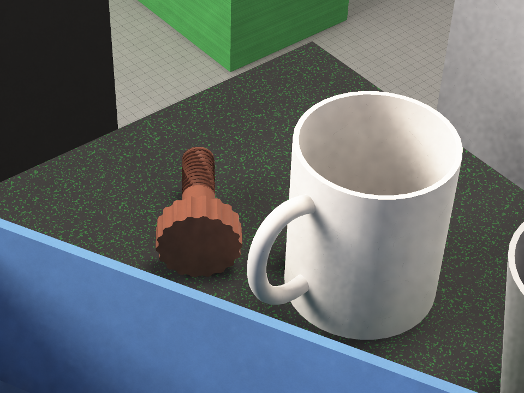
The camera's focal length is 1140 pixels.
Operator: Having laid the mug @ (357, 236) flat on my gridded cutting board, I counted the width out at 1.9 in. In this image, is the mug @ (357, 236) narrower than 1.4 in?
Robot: No
